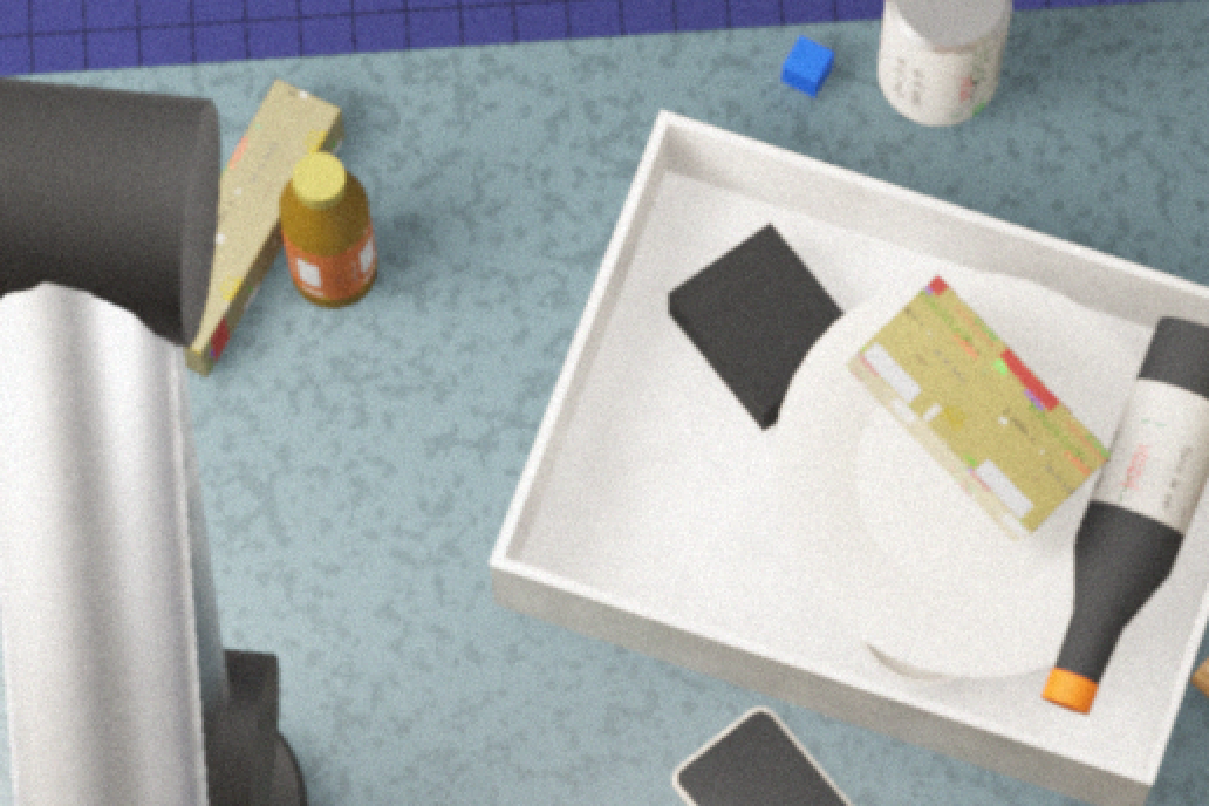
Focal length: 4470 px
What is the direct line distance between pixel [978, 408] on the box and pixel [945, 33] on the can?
roughly 25 centimetres

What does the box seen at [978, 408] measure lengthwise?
Estimated 14 centimetres.

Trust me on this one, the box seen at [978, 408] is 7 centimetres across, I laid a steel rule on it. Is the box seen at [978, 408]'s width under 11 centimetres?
Yes

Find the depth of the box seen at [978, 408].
That's 243 centimetres.

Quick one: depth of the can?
That's 253 centimetres.

